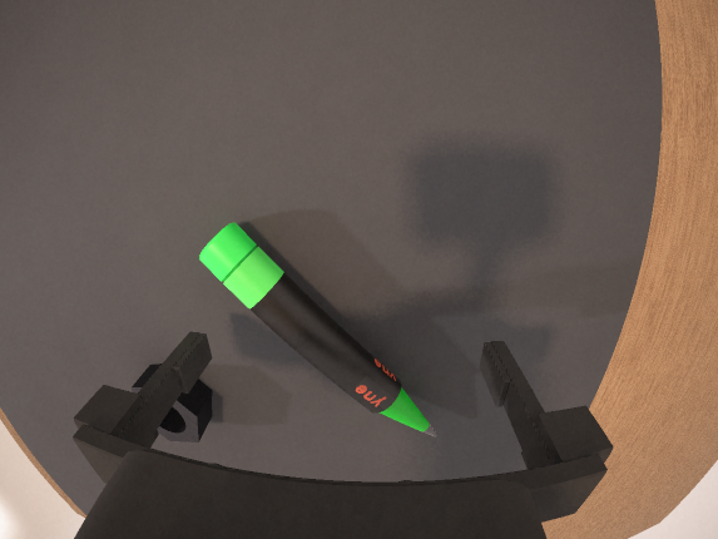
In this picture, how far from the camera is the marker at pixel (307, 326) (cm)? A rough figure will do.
12
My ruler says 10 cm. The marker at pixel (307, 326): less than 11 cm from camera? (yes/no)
Yes.
